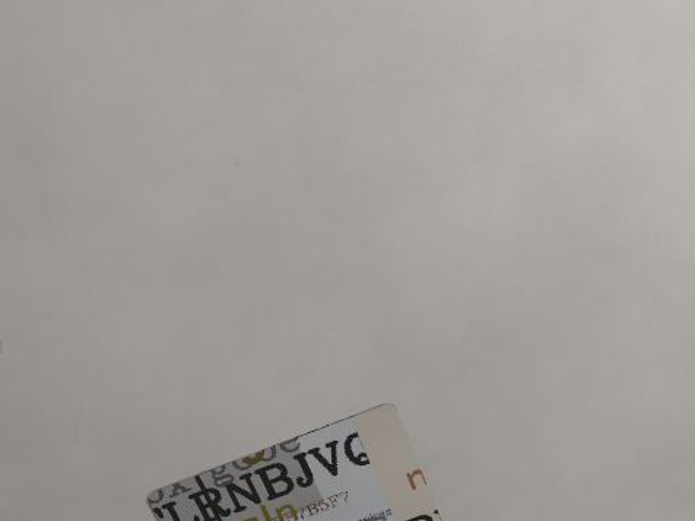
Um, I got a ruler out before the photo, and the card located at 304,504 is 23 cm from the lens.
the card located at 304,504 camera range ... 23 cm.
